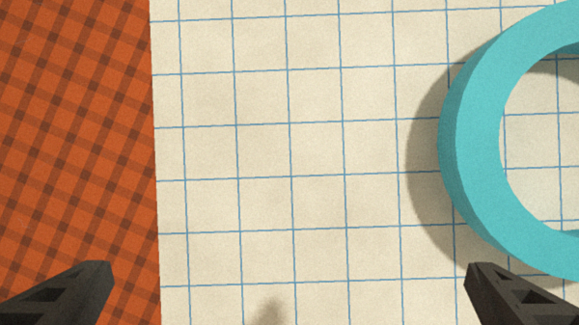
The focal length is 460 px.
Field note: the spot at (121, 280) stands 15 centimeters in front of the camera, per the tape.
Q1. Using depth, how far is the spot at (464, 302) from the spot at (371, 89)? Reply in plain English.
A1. The 3D distance between the spot at (464, 302) and the spot at (371, 89) comes to 7.5 centimeters.

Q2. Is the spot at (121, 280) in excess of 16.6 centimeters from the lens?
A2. no

